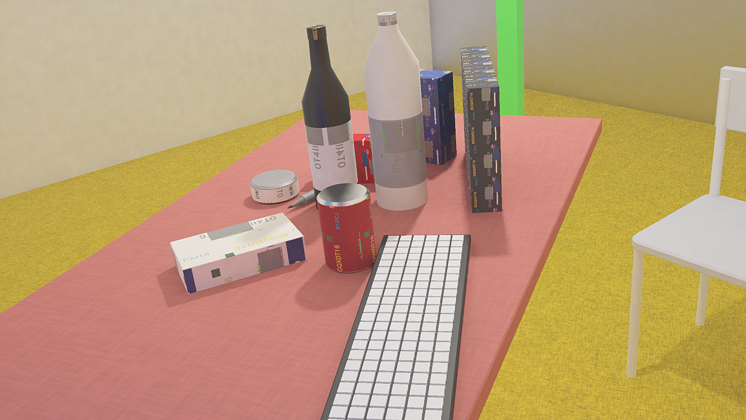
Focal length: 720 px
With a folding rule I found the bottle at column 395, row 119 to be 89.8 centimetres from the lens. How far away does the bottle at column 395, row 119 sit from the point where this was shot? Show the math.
Depth = 89.8 cm (given)
So the depth is 89.8 cm.
